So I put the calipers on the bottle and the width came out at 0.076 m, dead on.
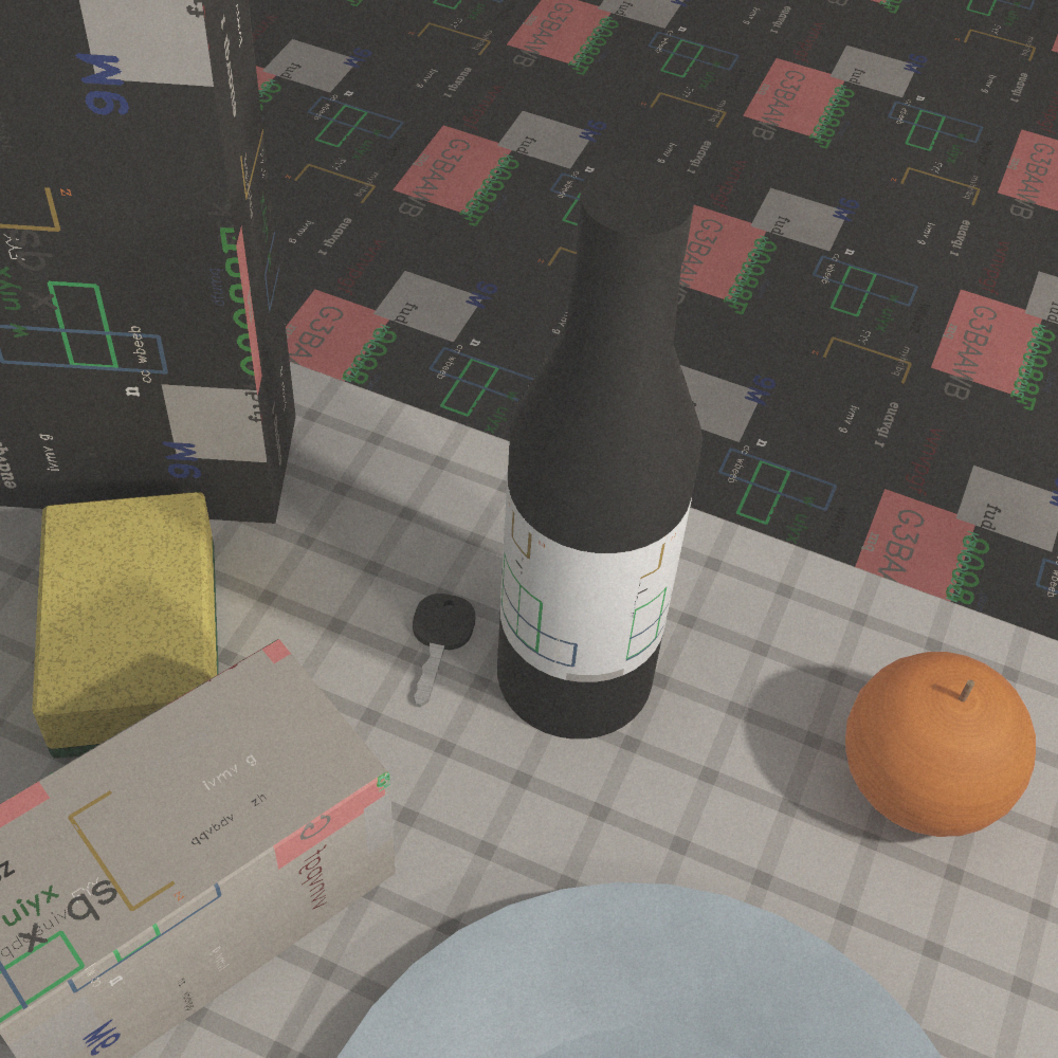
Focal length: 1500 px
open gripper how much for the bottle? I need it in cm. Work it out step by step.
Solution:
Actual size ≈ 7.6 cm (as stated)
No estimate is needed, so the answer is 7.6 cm.
